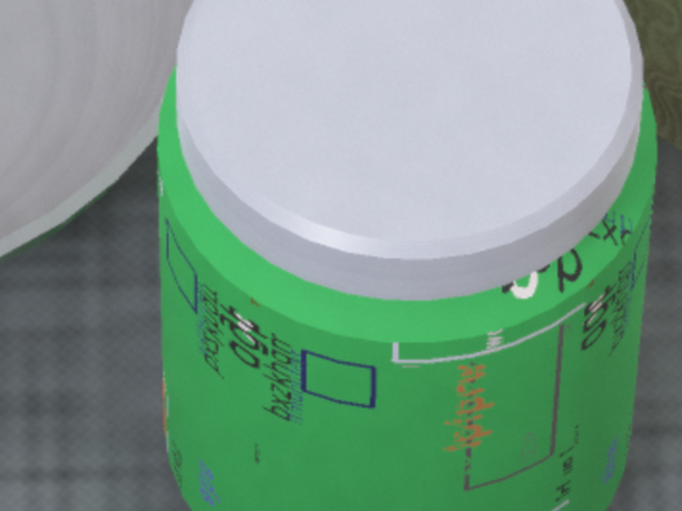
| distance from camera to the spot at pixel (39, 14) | 1.018 m |
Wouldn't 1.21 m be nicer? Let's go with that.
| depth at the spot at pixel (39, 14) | 1.018 m |
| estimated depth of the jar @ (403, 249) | 0.866 m |
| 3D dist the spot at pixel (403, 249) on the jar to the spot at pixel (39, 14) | 0.17 m |
